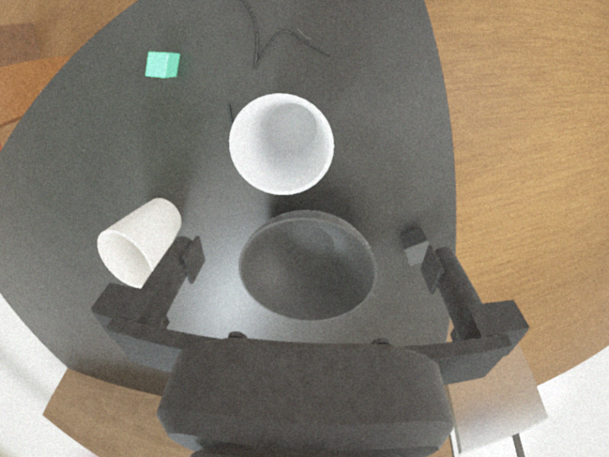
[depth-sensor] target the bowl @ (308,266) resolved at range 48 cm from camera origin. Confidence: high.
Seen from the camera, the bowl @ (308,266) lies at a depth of 48 cm.
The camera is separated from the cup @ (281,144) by 36.5 cm.
